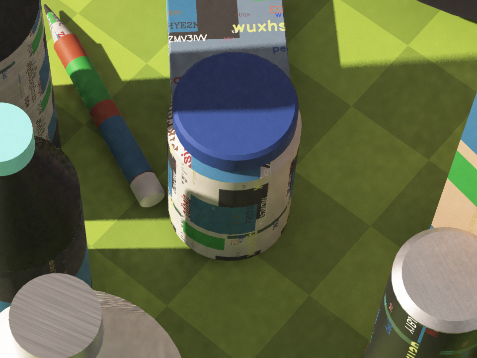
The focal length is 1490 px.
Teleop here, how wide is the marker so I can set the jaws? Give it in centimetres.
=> 1.5 cm
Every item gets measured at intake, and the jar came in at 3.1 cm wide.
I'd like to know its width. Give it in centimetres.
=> 3.1 cm
